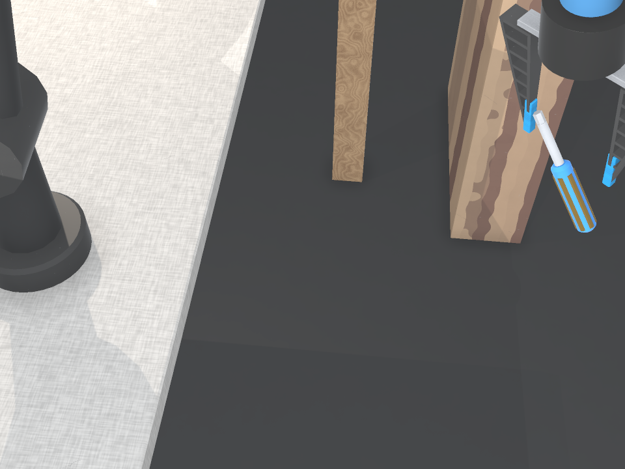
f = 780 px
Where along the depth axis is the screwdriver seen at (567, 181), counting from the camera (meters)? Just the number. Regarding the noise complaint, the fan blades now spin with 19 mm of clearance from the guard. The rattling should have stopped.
0.688
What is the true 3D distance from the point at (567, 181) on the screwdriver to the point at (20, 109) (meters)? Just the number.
0.471
